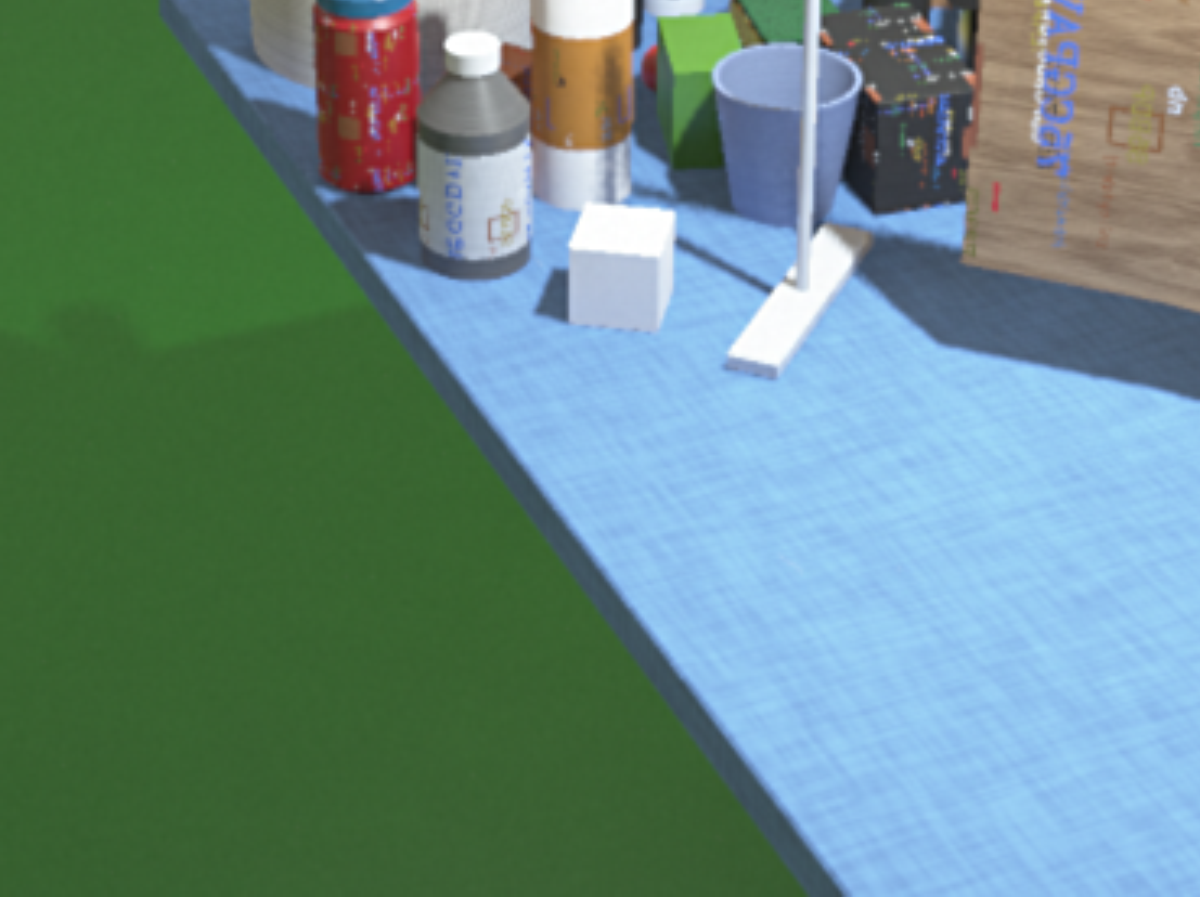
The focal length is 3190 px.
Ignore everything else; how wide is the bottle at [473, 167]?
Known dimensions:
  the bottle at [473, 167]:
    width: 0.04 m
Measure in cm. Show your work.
Real span ≈ 4.0 cm (your figure)
No estimate is needed, so the answer is 4.0 cm.
